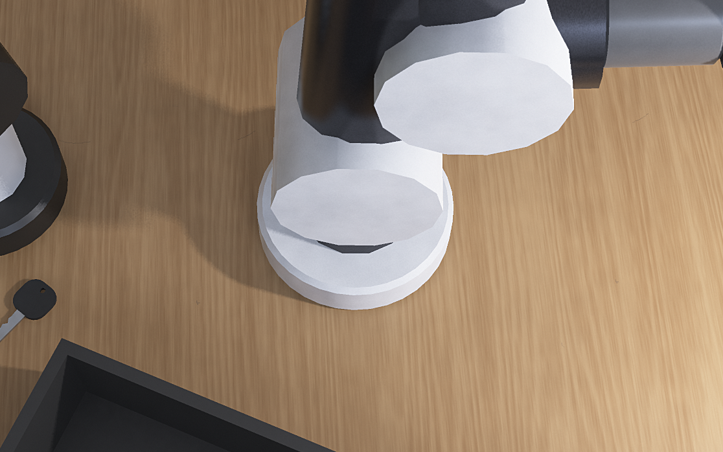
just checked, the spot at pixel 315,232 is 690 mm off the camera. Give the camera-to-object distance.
Using the given value, 690 mm.
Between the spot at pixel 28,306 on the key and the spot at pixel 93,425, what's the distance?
It comes to 82 mm.
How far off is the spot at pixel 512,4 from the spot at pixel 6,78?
Straight line: 260 mm.
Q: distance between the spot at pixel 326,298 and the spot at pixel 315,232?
It comes to 70 mm.
